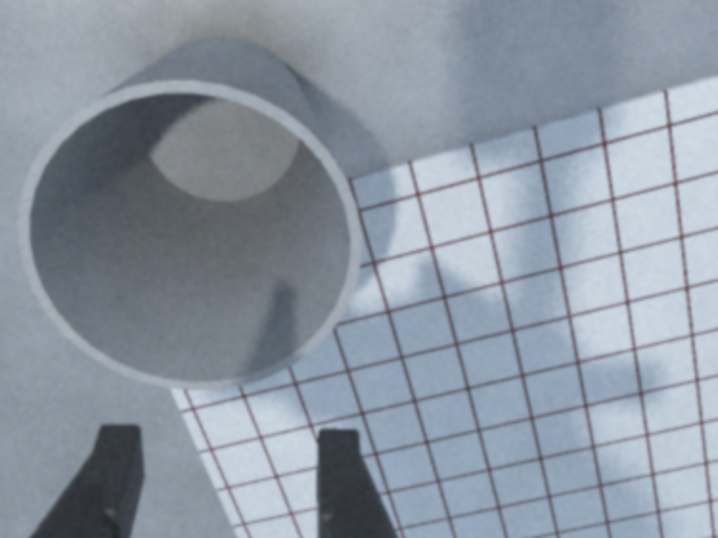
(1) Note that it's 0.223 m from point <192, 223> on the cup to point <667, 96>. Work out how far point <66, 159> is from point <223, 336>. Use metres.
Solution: 0.089 m
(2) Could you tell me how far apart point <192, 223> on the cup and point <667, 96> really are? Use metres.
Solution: 0.223 m
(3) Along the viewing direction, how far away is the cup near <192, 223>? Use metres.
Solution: 0.404 m
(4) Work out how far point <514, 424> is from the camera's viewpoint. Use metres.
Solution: 0.502 m
